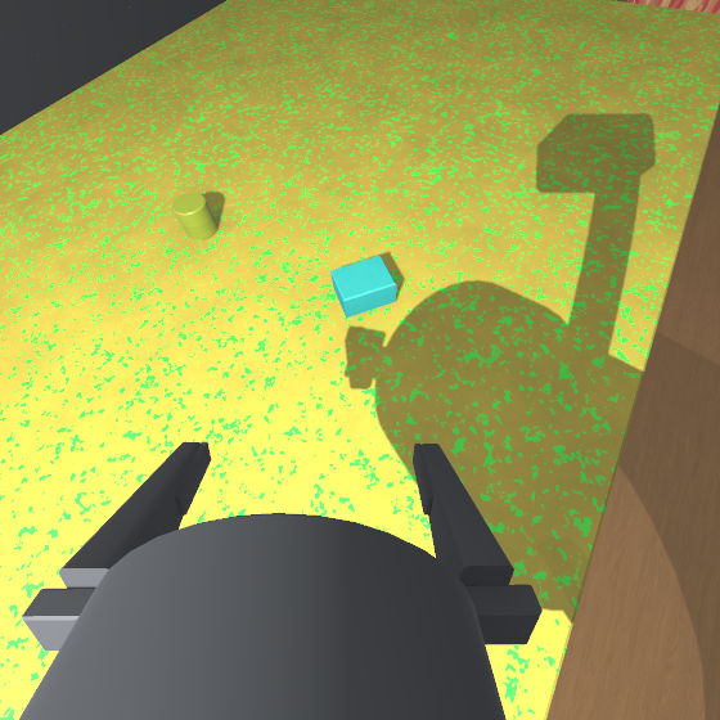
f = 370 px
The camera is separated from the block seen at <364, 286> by 11.5in.
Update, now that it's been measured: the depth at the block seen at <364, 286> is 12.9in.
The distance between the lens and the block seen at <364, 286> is 12.9in.
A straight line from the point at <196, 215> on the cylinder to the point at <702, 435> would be 64.4in long.
